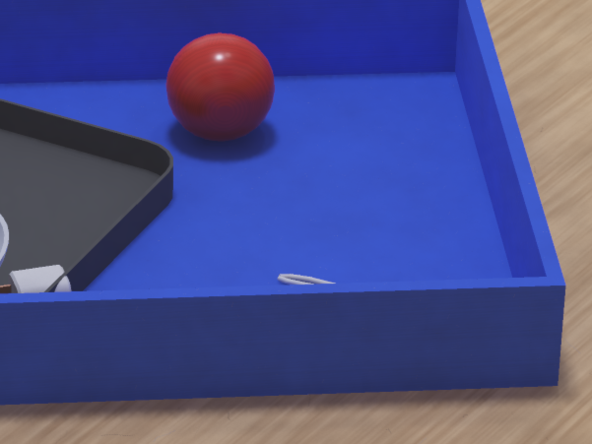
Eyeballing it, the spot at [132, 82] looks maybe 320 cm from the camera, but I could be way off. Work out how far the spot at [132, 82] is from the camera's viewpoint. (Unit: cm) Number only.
275

